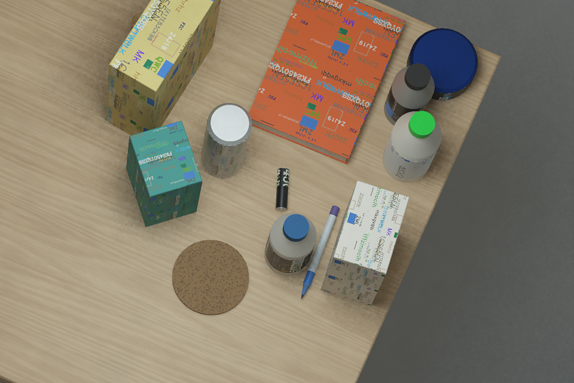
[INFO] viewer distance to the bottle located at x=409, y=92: 310 cm
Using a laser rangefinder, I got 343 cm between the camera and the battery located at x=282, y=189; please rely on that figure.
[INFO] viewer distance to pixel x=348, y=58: 348 cm
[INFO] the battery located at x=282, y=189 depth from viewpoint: 343 cm
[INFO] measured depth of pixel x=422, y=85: 336 cm
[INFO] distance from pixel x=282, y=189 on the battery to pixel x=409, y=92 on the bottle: 21 cm
